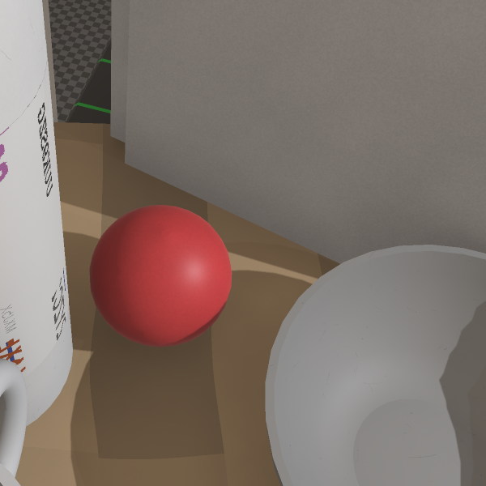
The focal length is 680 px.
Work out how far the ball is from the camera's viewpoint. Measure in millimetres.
Around 242 mm.
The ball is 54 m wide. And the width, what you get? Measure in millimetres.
Roughly 54 mm. The 54 m figure must have the wrong number or unit.
